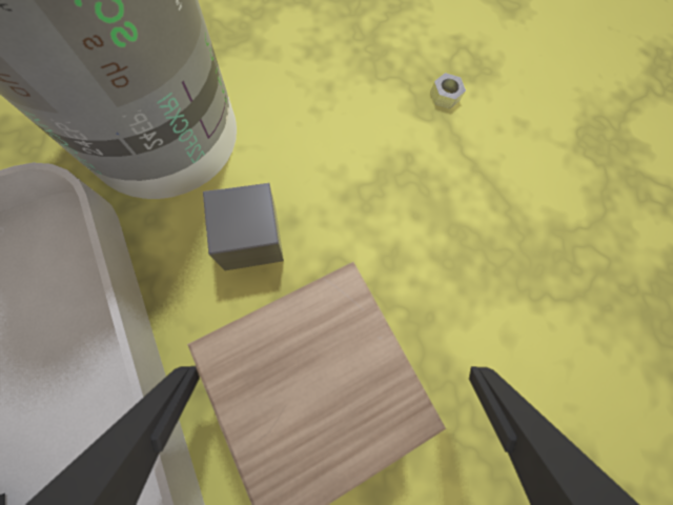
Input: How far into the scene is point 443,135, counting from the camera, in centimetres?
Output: 15.8 cm
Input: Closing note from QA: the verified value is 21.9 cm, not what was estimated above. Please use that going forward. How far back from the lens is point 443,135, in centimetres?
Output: 21.9 cm
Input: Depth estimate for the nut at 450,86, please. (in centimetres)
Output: 22.6 cm
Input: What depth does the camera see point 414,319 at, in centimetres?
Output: 18.4 cm
